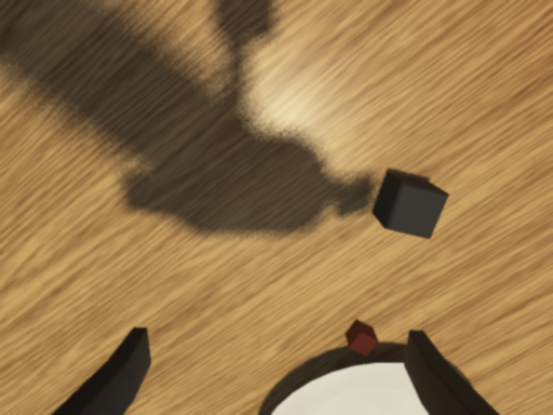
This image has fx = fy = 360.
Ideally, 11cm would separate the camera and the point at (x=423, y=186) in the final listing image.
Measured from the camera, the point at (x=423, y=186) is 23cm away.
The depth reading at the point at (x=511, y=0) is 22cm.
